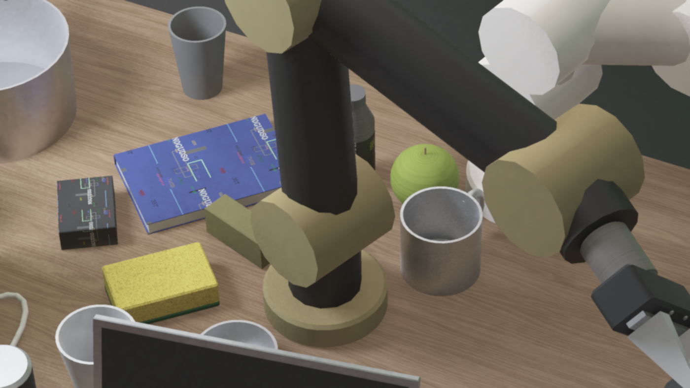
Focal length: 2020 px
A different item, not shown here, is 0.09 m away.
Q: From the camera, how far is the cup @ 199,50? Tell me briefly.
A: Around 2.45 m.
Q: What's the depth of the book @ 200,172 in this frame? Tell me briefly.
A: Maybe 2.4 m.
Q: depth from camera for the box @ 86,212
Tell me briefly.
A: About 2.33 m.
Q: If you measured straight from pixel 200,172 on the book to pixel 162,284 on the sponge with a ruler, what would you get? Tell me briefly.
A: Just about 0.21 m.
